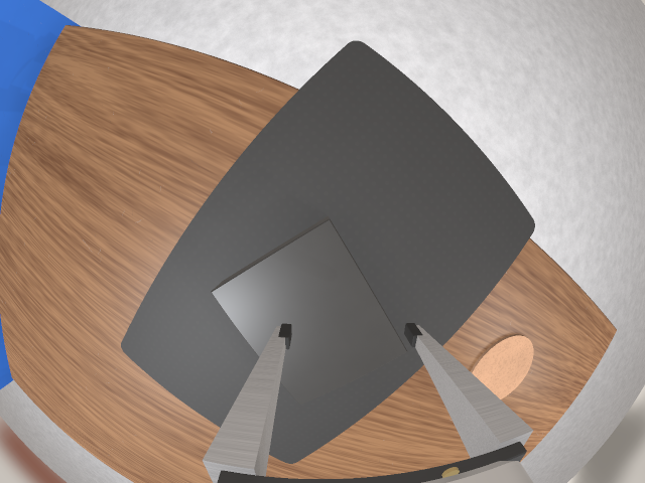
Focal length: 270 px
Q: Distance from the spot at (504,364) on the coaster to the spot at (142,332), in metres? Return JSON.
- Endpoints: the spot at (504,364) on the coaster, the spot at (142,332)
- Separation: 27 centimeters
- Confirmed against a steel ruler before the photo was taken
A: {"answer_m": 0.27}
